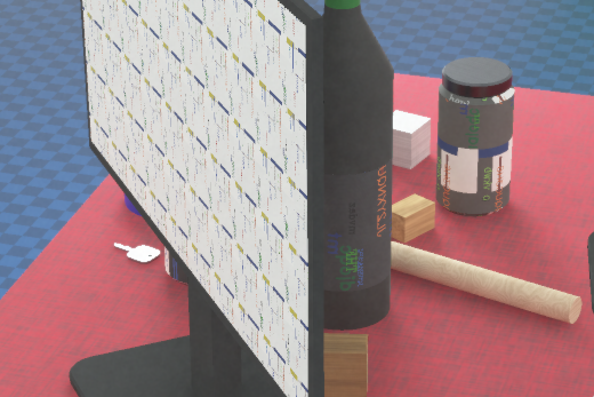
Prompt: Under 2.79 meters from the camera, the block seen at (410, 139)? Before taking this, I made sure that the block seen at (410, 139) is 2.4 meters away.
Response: yes

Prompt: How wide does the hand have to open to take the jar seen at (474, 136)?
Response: approx. 0.08 meters

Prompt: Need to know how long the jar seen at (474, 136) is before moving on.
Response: approx. 0.17 meters

